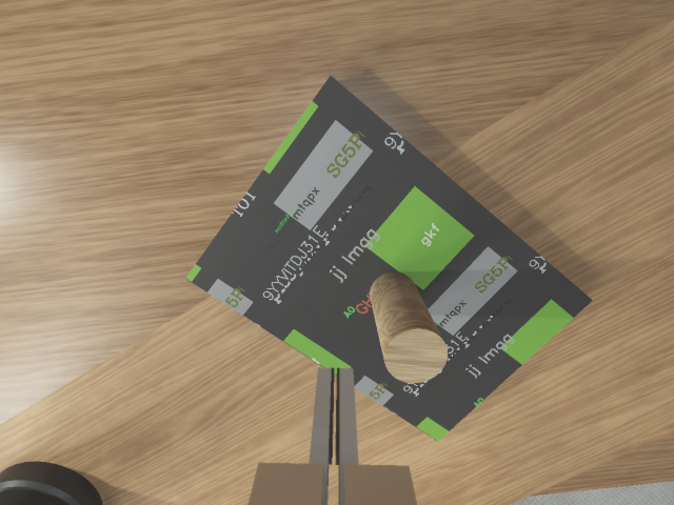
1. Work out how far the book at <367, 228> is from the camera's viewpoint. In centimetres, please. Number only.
23.8
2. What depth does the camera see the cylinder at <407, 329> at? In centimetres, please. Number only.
18.2
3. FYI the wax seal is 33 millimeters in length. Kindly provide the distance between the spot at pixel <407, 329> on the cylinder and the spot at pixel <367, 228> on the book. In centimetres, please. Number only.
7.7
